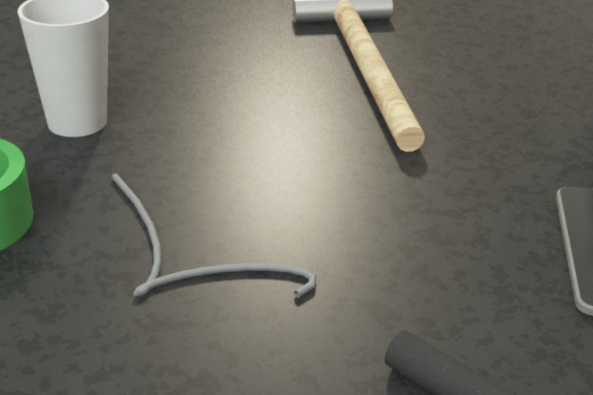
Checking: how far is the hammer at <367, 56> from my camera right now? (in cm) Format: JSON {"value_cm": 90.2}
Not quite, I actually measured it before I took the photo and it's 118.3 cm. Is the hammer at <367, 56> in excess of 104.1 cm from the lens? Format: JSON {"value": true}
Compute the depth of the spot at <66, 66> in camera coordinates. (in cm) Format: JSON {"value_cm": 99.5}
